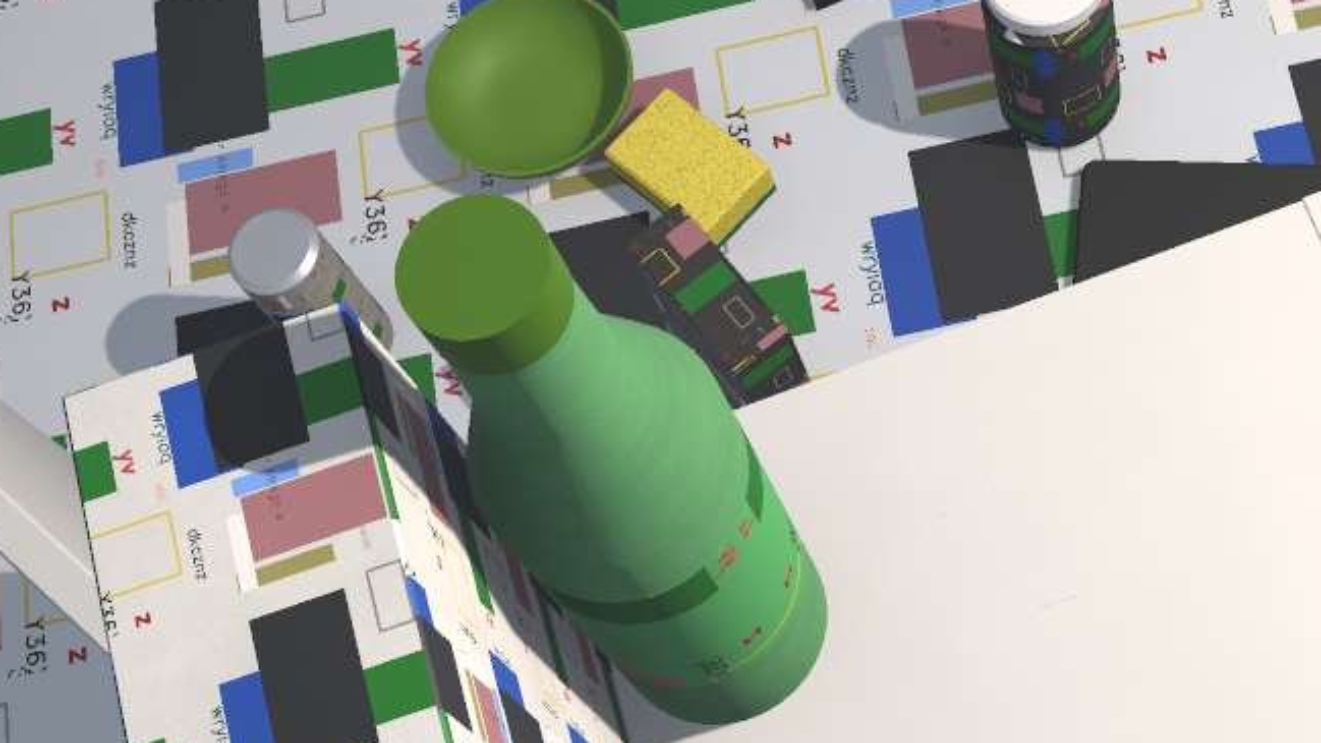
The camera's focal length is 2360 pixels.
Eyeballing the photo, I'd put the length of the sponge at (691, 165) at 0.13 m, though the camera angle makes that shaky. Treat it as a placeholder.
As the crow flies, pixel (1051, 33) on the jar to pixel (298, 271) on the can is 0.43 m.
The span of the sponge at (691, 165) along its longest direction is 0.09 m.
